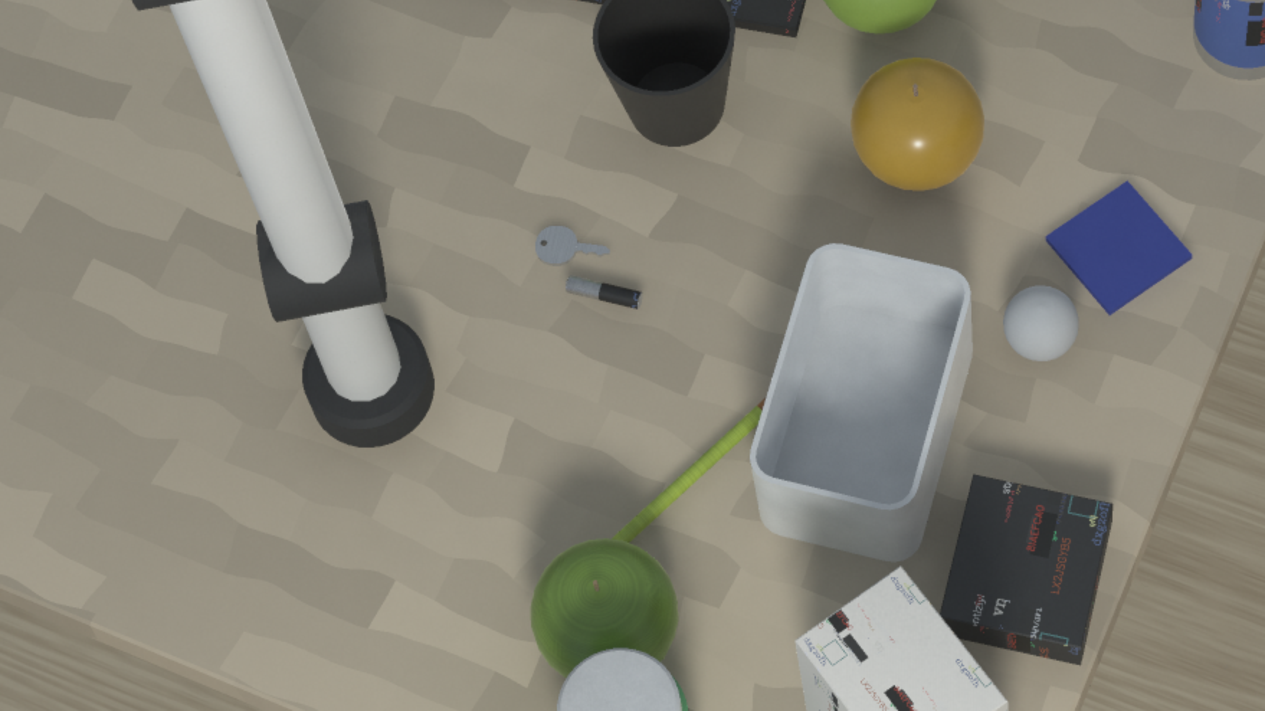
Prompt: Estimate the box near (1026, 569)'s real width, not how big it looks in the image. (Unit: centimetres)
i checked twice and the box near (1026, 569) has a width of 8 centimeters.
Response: 8 centimetres

